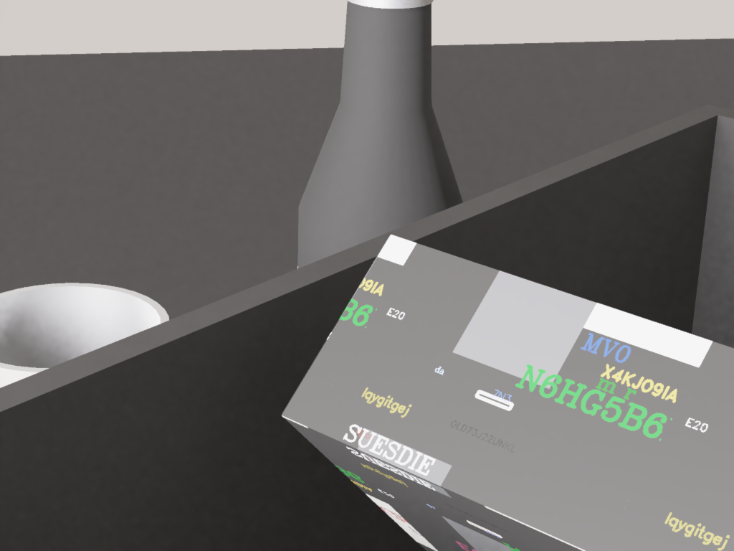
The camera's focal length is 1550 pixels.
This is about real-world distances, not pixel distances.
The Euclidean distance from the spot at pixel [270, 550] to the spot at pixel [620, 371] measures 13.9 centimetres.
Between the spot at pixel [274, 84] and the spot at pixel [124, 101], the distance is 46.3 centimetres.
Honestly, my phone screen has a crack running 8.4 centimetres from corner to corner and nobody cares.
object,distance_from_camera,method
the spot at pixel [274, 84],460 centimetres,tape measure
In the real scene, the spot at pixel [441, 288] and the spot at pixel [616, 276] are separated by 19.4 centimetres, point to point.
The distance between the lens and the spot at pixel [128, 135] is 410 centimetres.
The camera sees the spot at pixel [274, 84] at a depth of 460 centimetres.
